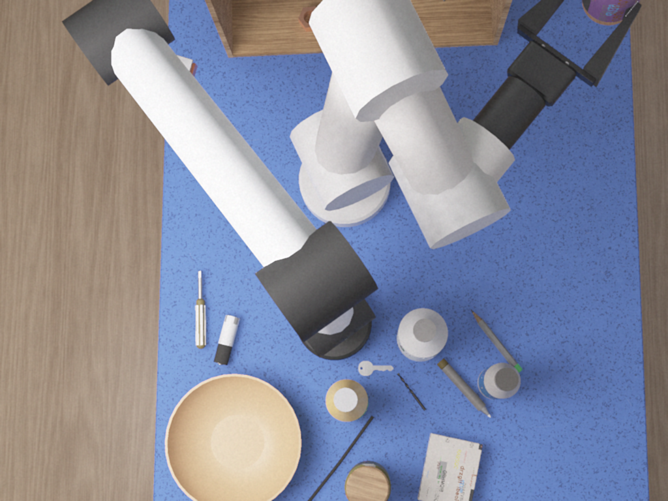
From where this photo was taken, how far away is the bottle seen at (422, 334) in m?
1.352 metres
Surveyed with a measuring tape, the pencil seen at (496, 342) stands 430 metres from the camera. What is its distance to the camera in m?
Roughly 1.485 metres. The 430 metres figure must have the wrong number or unit.
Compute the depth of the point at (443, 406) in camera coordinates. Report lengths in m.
1.484 metres
